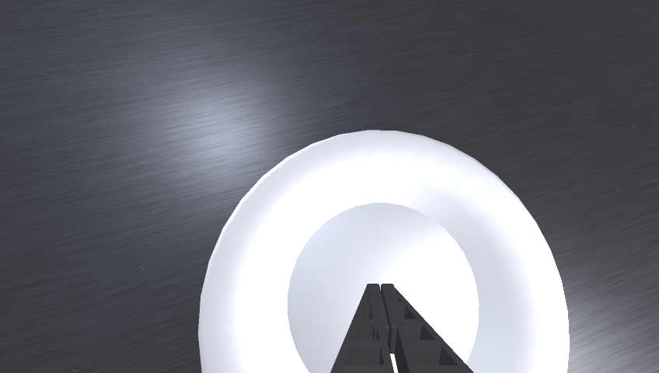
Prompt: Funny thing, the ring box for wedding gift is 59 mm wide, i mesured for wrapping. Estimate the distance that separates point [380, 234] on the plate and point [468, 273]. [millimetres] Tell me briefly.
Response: Around 71 mm, point to point.

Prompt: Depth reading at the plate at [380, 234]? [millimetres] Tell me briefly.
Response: Somewhere near 199 mm.

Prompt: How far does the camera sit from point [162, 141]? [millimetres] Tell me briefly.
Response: That's 203 mm.

